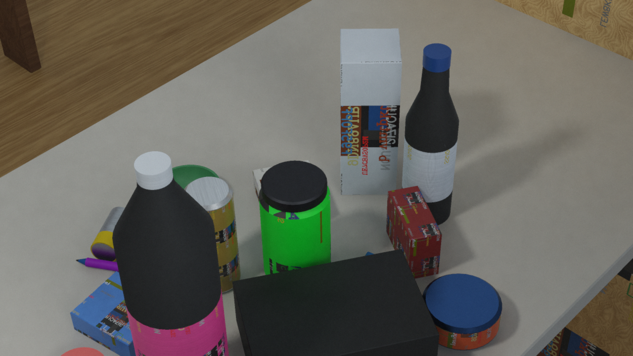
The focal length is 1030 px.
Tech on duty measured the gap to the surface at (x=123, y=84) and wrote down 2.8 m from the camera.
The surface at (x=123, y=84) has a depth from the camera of 2.8 m.
